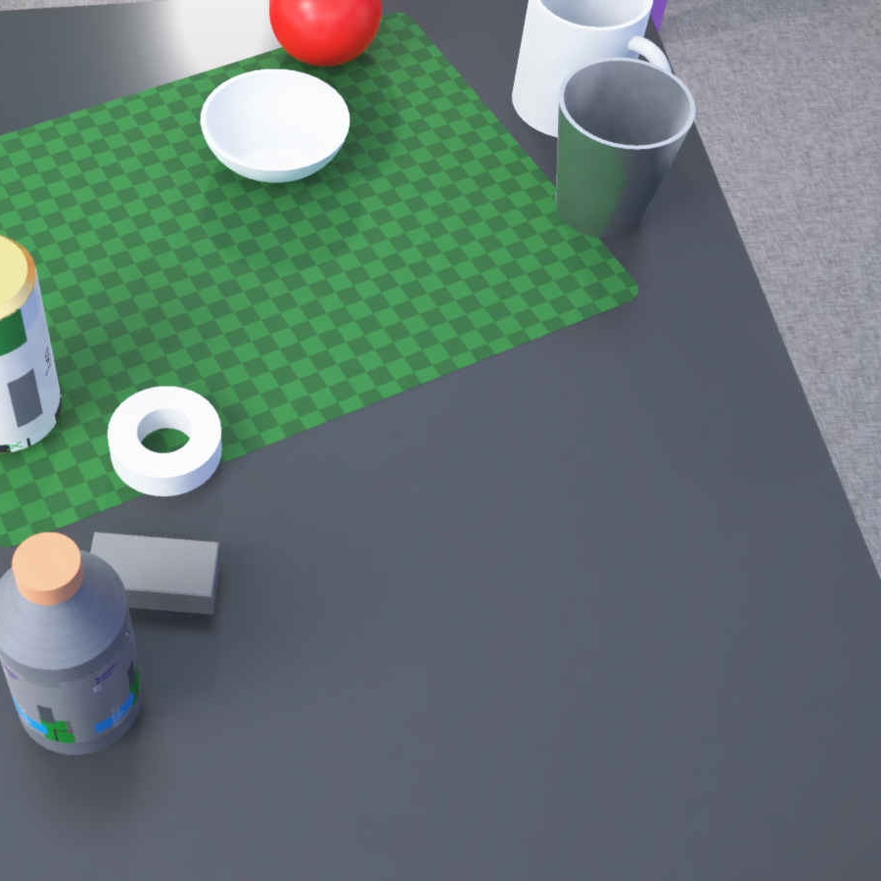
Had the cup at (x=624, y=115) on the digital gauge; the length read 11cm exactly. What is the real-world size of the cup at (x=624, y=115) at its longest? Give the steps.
Actual size = 11.0 cm, as given
There's nothing to calculate: the length is 11.0 cm.
